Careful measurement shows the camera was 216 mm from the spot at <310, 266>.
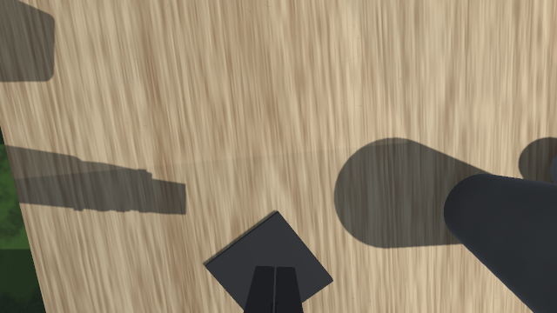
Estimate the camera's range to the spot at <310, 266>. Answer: From what you told me, 216 mm.
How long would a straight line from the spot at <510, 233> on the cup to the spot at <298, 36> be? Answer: I get 165 mm.
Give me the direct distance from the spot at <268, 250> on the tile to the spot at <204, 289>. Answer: It comes to 60 mm.
